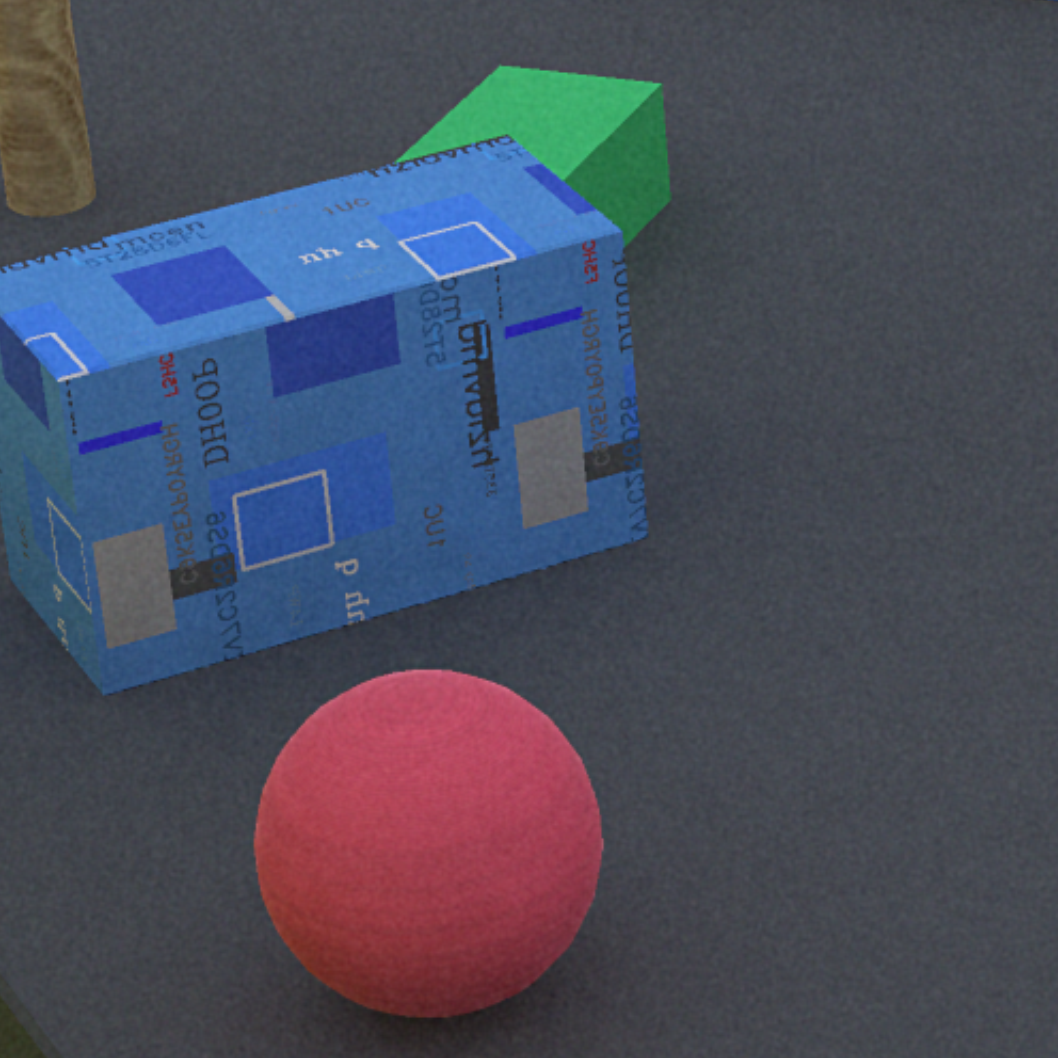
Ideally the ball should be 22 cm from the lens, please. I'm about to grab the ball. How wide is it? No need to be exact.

around 7 cm

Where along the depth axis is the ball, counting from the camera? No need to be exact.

around 96 cm

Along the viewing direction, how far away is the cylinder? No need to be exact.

around 131 cm

